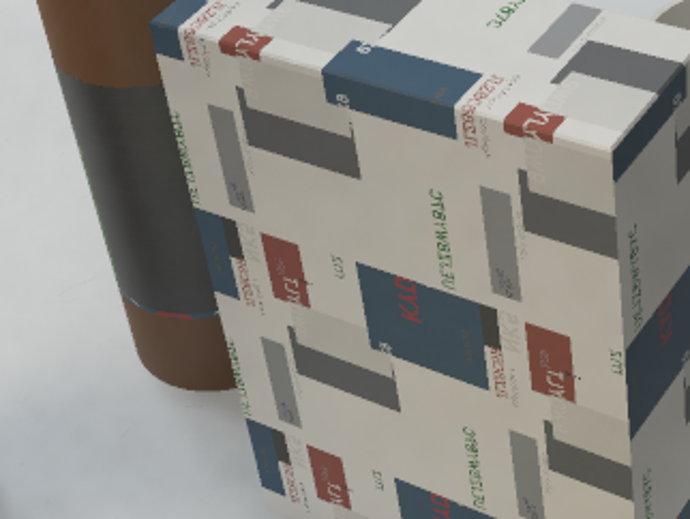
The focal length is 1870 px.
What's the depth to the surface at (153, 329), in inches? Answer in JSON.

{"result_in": 29}

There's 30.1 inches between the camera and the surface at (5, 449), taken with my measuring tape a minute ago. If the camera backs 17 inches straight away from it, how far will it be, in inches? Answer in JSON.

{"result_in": 47.1}

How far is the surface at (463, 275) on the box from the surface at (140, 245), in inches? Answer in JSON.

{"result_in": 7.9}

